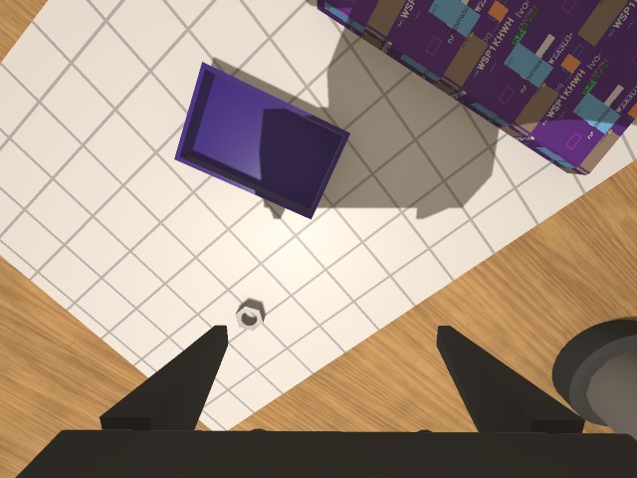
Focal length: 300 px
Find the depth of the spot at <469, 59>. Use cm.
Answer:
16.7
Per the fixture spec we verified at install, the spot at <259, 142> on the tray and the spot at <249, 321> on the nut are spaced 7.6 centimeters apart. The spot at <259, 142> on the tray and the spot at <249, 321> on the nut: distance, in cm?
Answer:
7.6
